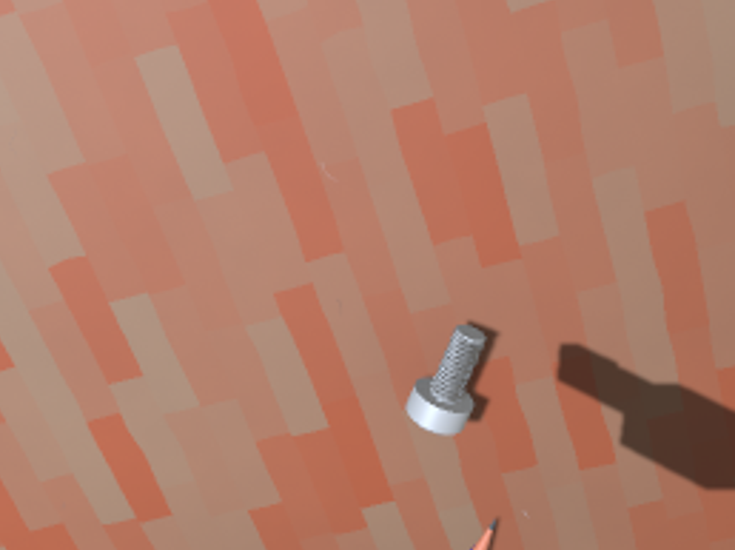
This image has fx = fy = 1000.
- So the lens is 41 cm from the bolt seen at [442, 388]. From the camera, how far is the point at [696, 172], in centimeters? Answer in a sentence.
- The camera is 38.8cm from the point at [696, 172].
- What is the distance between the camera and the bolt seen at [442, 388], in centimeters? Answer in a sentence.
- The stated value is 41cm.
